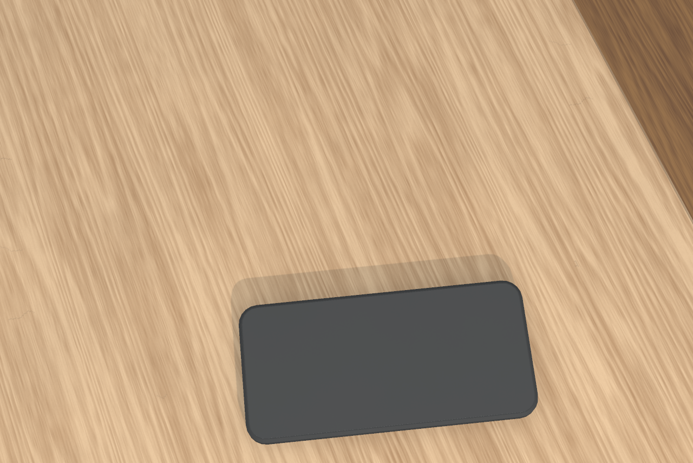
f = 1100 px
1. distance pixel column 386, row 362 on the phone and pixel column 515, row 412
2.6 in
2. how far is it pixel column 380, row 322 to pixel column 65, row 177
7.3 in
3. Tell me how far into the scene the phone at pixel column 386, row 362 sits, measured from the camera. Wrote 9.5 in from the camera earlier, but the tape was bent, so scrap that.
21.3 in
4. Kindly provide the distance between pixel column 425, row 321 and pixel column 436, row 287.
0.8 in
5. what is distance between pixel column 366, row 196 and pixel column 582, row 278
4.7 in
